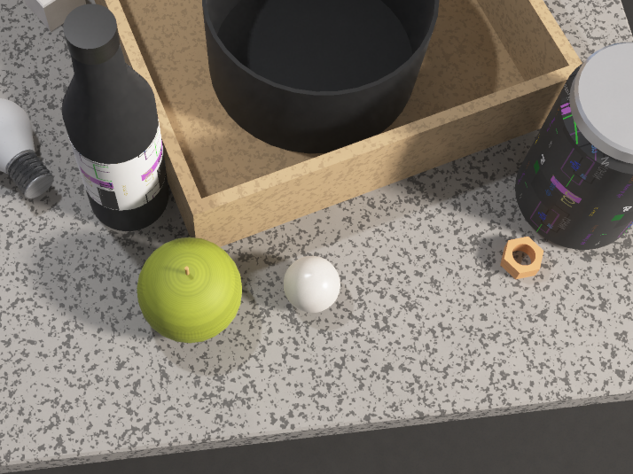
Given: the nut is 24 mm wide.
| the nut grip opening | 24 mm |
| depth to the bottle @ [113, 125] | 590 mm |
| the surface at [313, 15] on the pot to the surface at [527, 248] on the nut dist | 225 mm |
